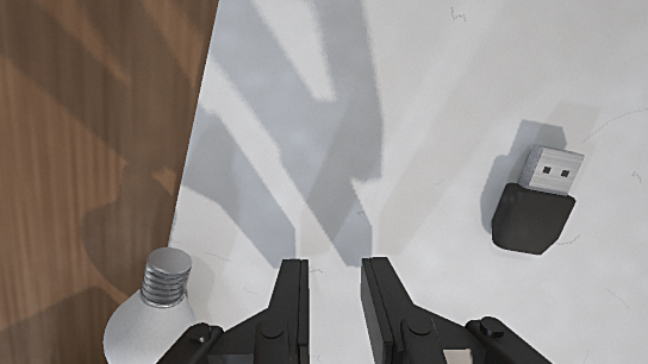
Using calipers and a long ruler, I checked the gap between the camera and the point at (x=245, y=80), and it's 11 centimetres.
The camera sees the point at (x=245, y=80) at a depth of 11 centimetres.
